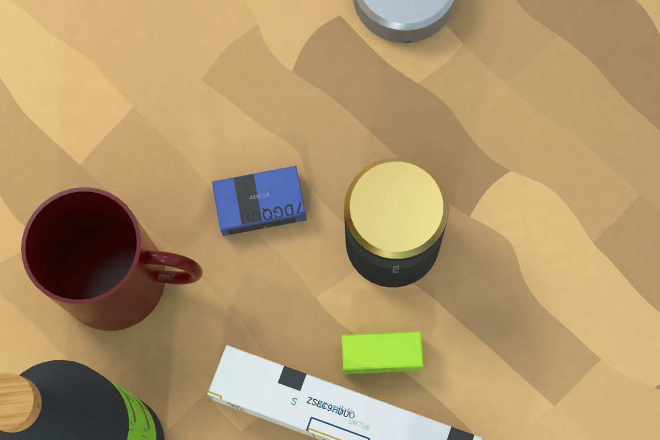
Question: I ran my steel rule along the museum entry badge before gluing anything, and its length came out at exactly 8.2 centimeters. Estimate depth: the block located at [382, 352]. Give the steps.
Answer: True size: about 6.0 cm
Edges: (342, 354), (422, 350)
Size in pixels = sqrt((422 - 342)^2 + (354 - 350)^2) = 80 px
Focal length: about 1250 px
Distance = focal length * true size / size in pixels = 1250 * 6.0 / 80 = 93.8 cm
